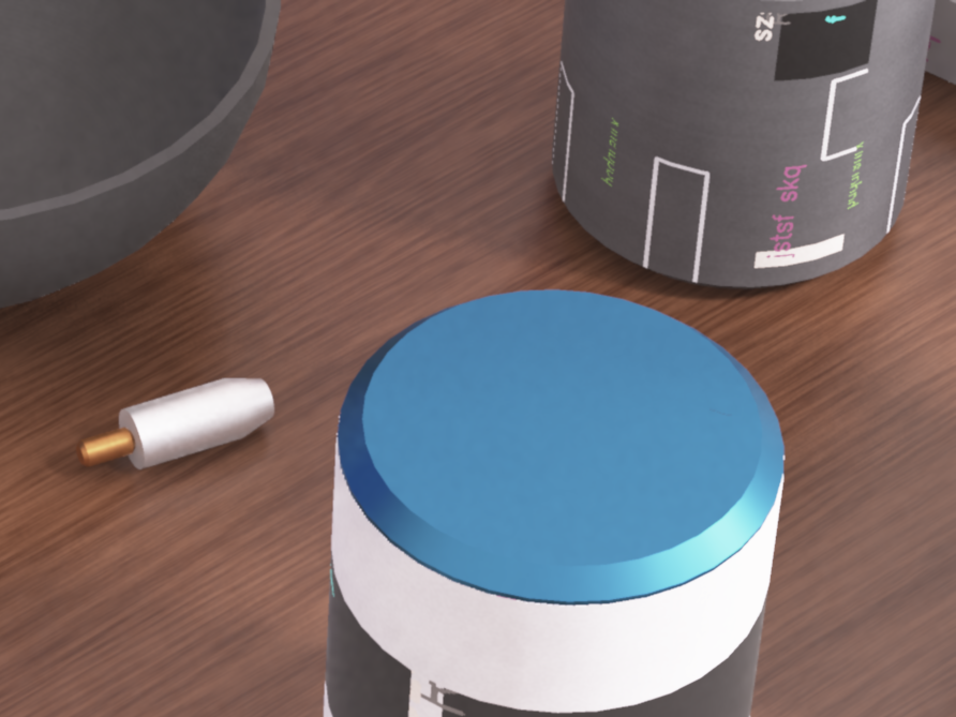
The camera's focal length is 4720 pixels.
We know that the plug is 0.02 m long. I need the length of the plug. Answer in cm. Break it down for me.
Actual size = 2.0 cm (your figure)
Answer: 2.0 cm
